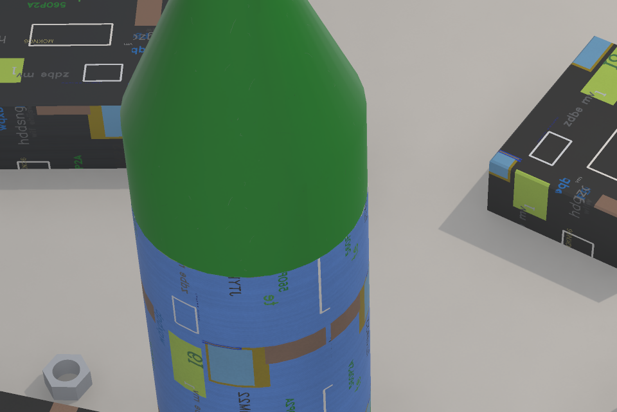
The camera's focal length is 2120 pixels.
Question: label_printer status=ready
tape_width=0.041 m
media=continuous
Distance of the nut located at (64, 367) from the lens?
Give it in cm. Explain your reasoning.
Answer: Actual span ≈ 1.8 cm
Opposite edges: (44, 377), (90, 377)
Span in pixels = 90 - 44 = 46 px
Distance = focal length × actual span / span in pixels = 2120 × 1.8 / 46 = 83.0 cm
